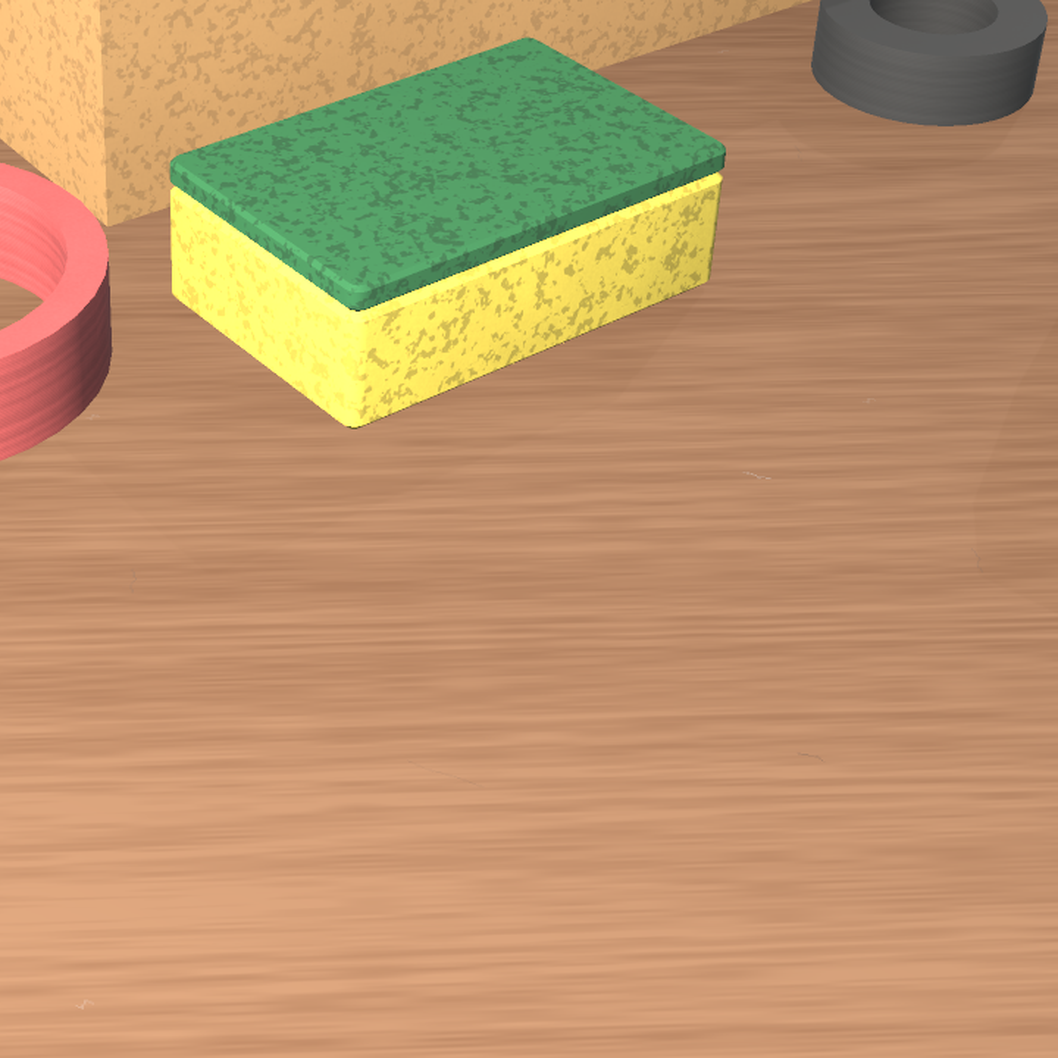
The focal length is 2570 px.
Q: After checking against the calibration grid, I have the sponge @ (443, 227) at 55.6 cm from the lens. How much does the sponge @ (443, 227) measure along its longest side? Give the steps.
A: Distance from the camera = 55.6 cm (from the question)
Edges: (200, 314), (714, 139)
Size in the image = sqrt((714 - 200)**2 + (314 - 139)**2) = 543 px
Real size = distance from the camera * size in the image / focal length = 55.6 * 543 / 2570 = 11.7 cm
